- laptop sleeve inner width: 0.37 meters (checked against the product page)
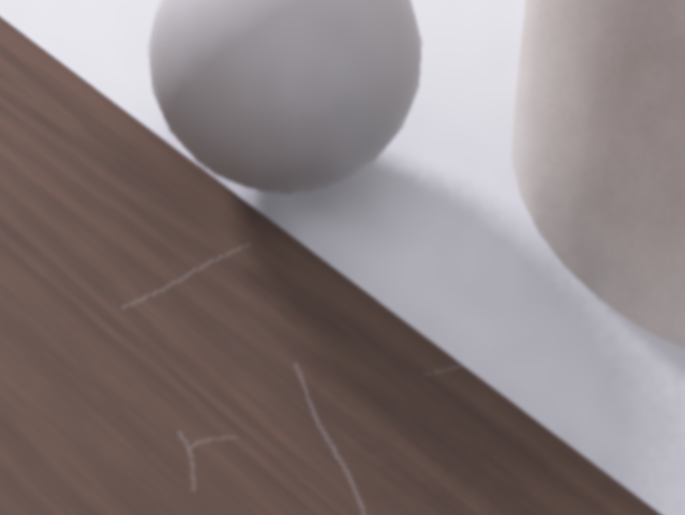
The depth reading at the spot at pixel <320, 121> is 0.263 meters.
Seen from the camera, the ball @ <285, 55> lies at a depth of 0.259 meters.
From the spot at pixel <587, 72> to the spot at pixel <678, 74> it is 0.018 meters.
